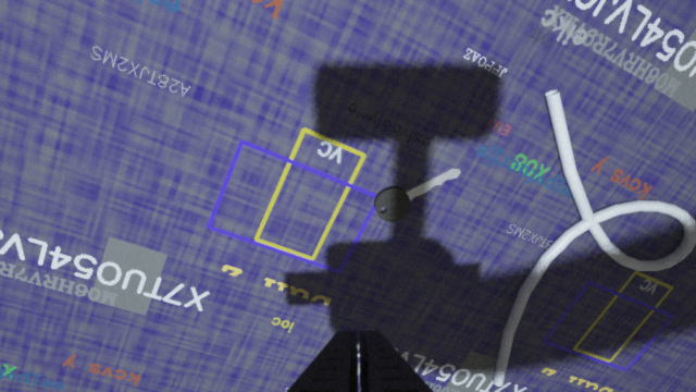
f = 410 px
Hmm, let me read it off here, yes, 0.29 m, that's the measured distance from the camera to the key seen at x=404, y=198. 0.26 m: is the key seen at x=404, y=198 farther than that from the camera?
yes

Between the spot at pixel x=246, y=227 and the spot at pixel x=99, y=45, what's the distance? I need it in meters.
I get 0.139 m.

